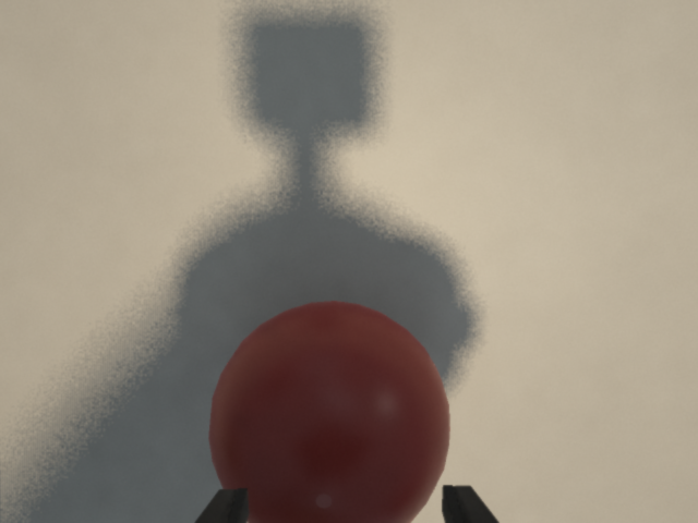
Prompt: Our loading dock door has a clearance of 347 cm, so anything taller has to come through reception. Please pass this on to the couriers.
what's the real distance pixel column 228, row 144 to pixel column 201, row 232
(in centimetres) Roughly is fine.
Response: 3

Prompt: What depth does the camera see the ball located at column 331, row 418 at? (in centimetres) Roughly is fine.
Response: 11

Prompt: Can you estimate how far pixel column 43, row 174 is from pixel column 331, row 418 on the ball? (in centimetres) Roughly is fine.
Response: 14

